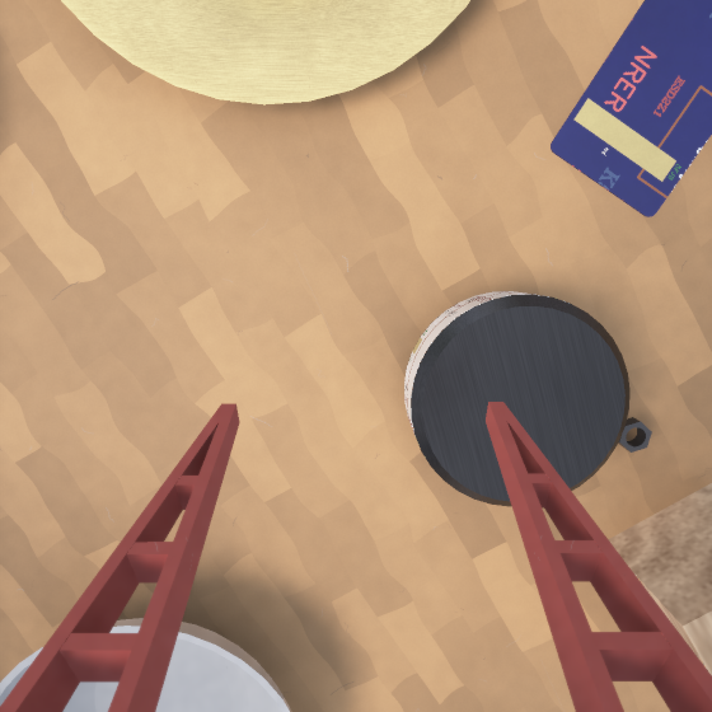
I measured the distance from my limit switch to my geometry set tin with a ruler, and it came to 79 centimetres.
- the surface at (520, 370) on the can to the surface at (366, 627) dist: 15.1 centimetres
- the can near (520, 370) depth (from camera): 18.7 centimetres
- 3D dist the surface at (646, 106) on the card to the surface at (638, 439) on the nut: 14.2 centimetres
